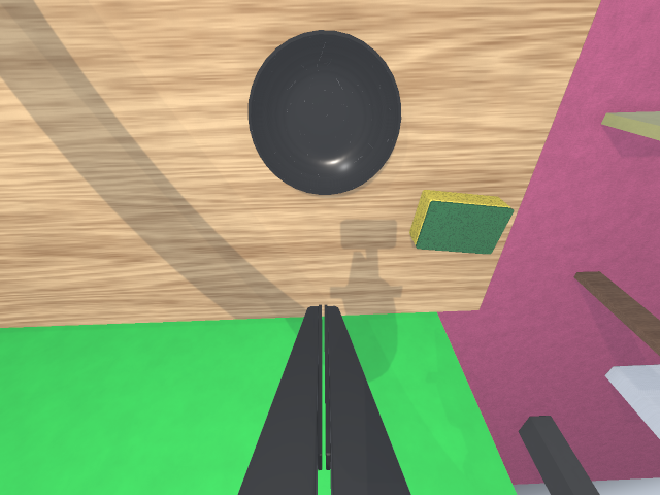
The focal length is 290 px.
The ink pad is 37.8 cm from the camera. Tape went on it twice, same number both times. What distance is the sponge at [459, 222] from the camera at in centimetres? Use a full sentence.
Seen from the camera, the sponge at [459, 222] lies at a depth of 37.1 cm.

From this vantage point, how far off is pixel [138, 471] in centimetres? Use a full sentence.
Pixel [138, 471] sits 48.7 cm from the camera.

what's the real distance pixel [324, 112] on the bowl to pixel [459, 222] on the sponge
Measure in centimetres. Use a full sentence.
The vector from pixel [324, 112] on the bowl to pixel [459, 222] on the sponge has a length of 21.3 cm.

